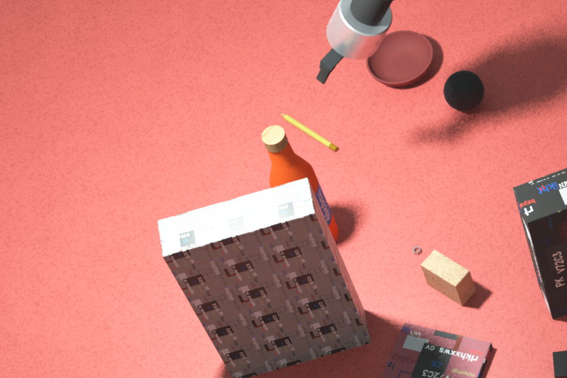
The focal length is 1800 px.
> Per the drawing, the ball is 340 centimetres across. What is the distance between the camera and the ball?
248 centimetres.
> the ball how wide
Roughly 6 centimetres. The 340 centimetres figure must have the wrong number or unit.
